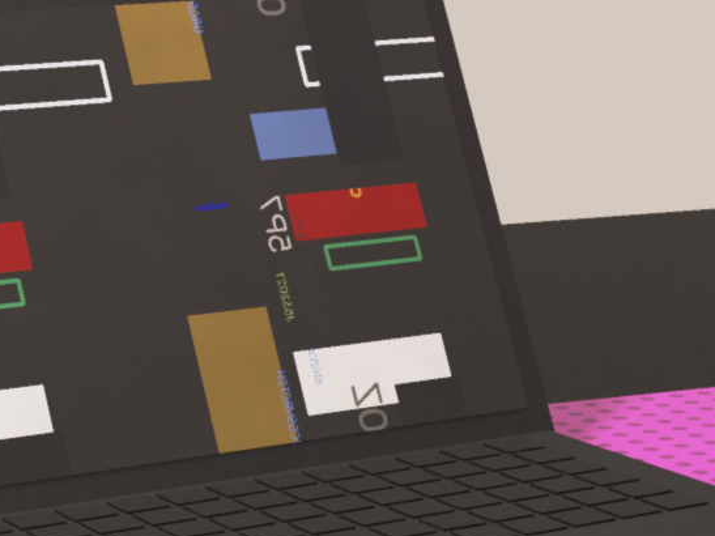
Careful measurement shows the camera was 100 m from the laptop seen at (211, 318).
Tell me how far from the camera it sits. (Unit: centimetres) 100 m can't be right. It looks like about 102 cm.
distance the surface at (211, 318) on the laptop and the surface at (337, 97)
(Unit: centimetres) It comes to 10.7 cm.
